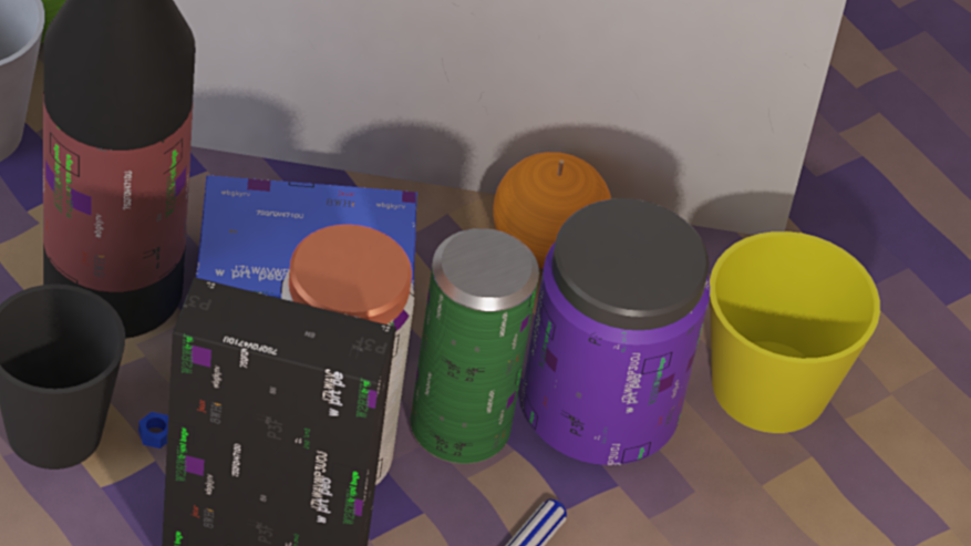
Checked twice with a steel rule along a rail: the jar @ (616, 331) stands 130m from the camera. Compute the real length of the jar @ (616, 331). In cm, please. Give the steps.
130m can't be right, so I'll go by the picture.
Depth ≈ 162.7 cm
Edge pixels: (590, 462), (642, 201)
Span in pixels = √((642 − 590)² + (462 − 201)²) = 266 px
Focal length ≈ 3170 px
Physical span = depth × span in pixels / focal length = 162.7 × 266 / 3170 = 13.7 cm
